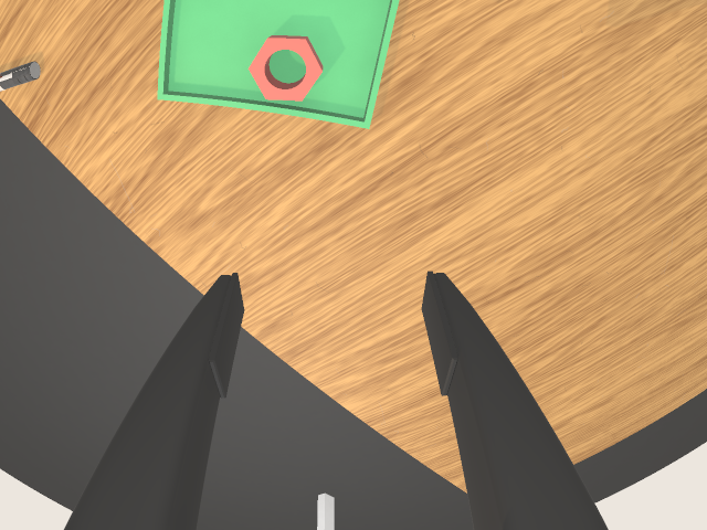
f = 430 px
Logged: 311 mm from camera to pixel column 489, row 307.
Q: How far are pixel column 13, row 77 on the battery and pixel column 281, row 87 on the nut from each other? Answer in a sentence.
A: It comes to 168 mm.
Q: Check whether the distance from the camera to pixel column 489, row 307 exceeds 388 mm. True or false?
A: false
